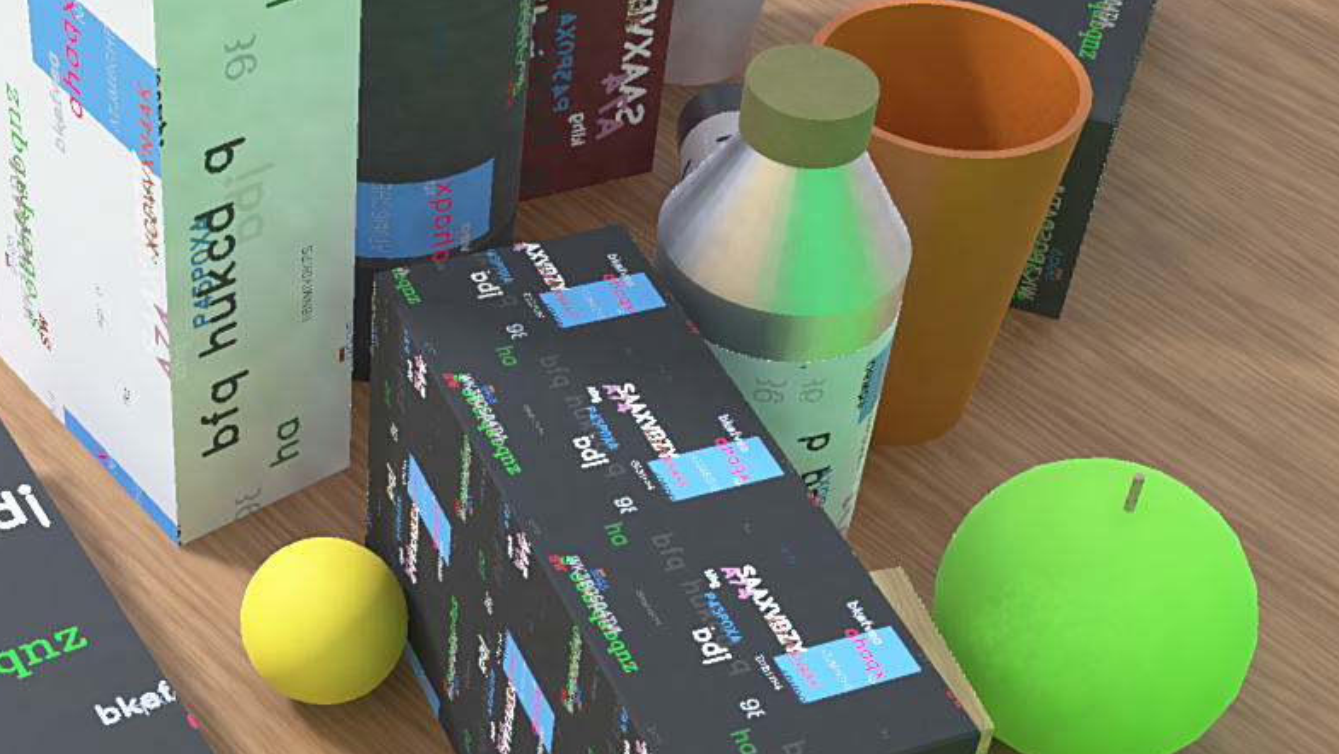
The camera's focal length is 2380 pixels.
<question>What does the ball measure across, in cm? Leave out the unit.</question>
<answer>3.9</answer>
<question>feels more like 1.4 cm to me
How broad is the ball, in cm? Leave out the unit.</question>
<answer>3.9</answer>
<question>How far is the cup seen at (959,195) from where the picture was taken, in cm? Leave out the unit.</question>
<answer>58.4</answer>
